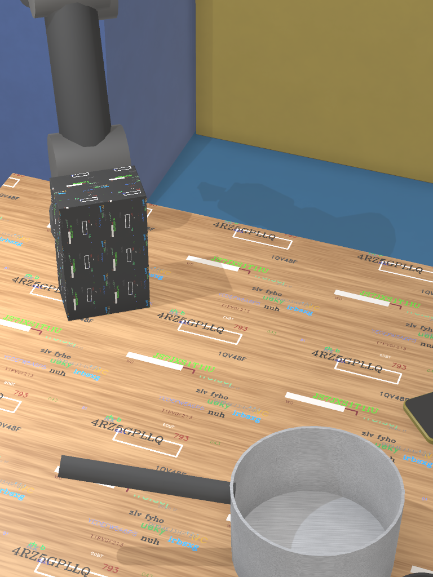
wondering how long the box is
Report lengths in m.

0.2

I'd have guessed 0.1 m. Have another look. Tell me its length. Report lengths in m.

0.2

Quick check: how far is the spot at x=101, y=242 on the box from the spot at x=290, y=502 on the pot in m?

0.4

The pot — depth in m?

1.5

